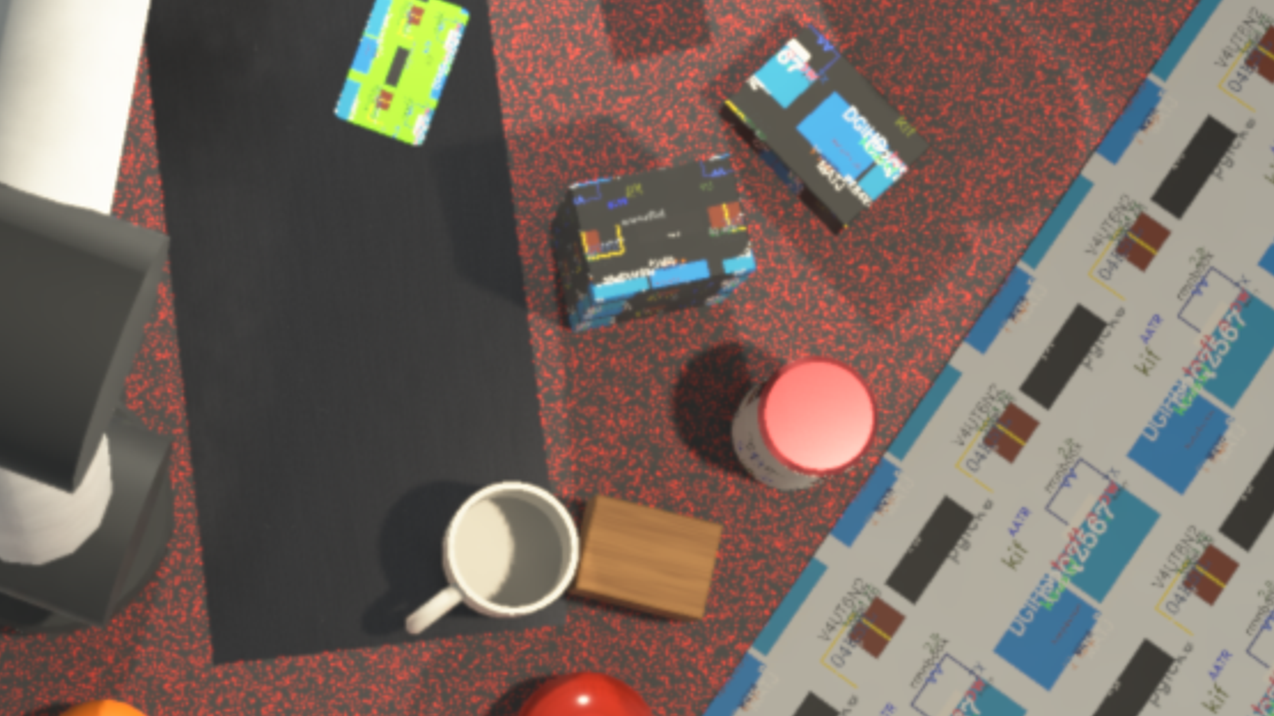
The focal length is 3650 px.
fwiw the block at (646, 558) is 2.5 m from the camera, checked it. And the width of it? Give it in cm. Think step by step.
Distance: about 250.0 cm, as given
Endpoints: (579, 542), (711, 575)
Span in the image = sqrt((711 - 579)^2 + (575 - 542)^2) = 136 px
Physical span = distance * span in the image / focal length = 250.0 * 136 / 3650 = 9.3 cm
